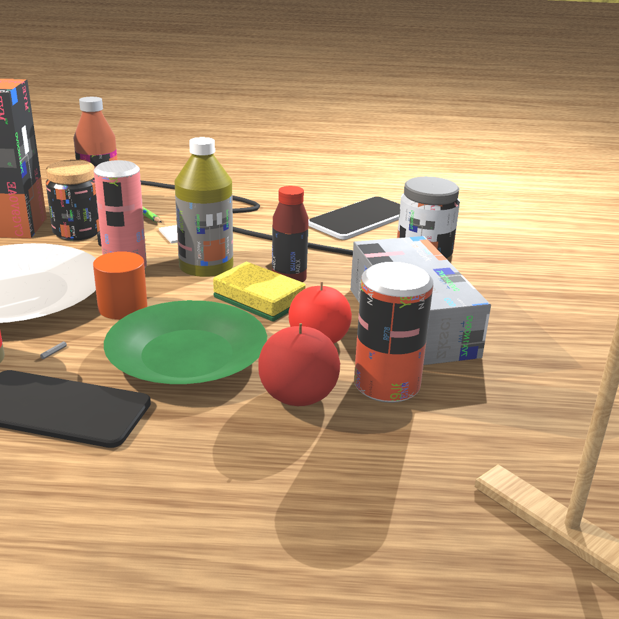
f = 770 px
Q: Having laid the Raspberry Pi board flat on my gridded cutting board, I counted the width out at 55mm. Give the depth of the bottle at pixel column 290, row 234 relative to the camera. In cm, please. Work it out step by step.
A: True size ≈ 4.2 cm
Edges: (272, 233), (308, 234)
Size in pixels = √((308 - 272)² + (234 - 233)²) = 36 px
Depth = focal length · true size / size in pixels = 770 · 4.2 / 36 = 89.8 cm
